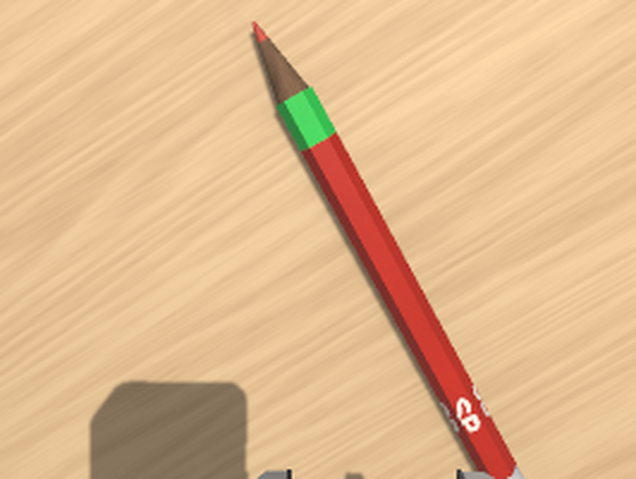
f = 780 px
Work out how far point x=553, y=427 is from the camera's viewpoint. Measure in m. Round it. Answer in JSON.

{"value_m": 0.21}

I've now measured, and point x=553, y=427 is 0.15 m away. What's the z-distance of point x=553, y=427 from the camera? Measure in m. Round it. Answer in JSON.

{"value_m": 0.15}

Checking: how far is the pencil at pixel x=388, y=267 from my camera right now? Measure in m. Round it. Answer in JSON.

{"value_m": 0.14}

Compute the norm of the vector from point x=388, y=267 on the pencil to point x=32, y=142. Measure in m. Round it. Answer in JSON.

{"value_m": 0.07}

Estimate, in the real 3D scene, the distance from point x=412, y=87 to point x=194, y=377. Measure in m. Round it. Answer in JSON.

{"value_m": 0.07}

